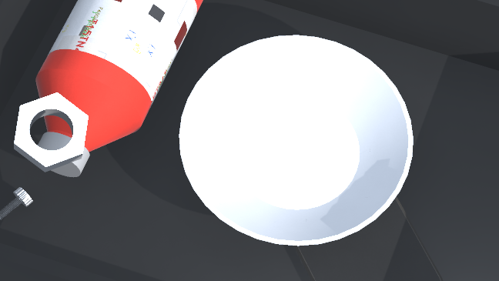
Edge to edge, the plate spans 14.2cm.
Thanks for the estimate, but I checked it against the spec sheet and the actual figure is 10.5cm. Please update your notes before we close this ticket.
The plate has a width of 10.5cm.
